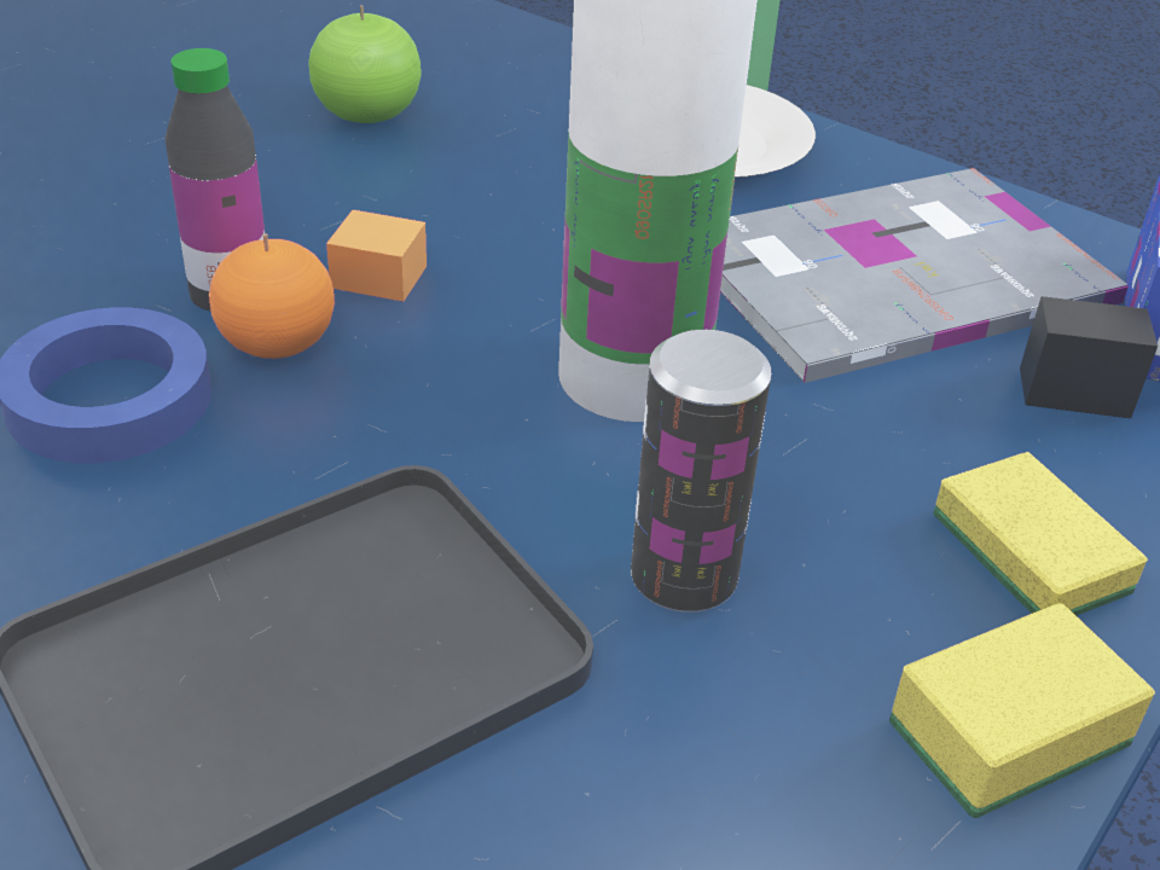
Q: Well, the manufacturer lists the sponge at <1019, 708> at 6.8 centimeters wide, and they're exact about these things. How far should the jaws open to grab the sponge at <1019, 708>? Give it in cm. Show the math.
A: Real span = 6.8 cm (as stated)
There's nothing to calculate: the width is 6.8 cm.
